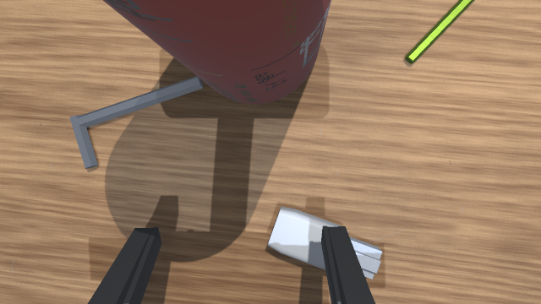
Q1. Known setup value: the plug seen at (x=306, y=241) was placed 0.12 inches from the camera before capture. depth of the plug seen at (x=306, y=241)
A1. That 0.12 inches doesn't fit this picture. I'd estimate 5.3 inches.

